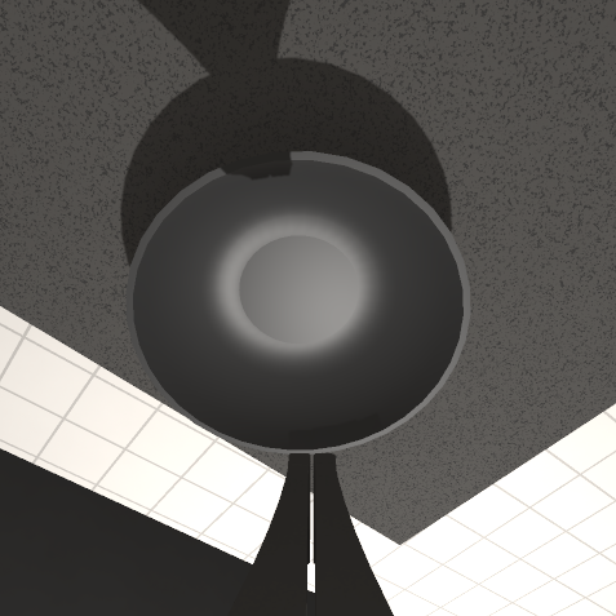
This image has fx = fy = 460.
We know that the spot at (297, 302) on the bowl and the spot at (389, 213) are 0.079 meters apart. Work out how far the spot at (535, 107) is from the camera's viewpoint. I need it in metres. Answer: 0.233 meters.
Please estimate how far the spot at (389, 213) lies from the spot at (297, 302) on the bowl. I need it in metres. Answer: 0.079 meters.
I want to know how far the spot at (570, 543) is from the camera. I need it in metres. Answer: 0.392 meters.
